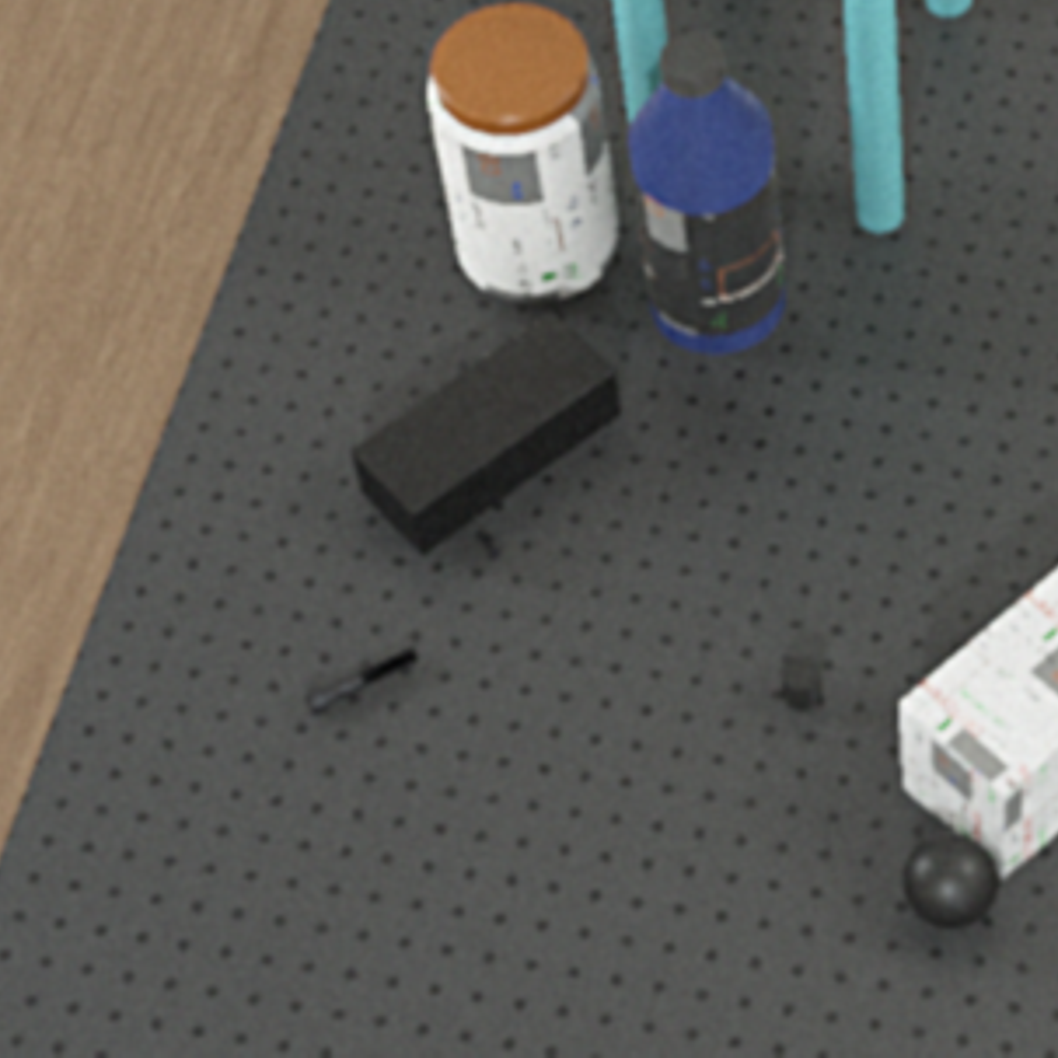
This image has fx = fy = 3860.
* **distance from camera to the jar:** 1.84 meters
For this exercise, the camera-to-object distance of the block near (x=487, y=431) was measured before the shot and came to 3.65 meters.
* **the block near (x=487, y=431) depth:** 3.65 meters
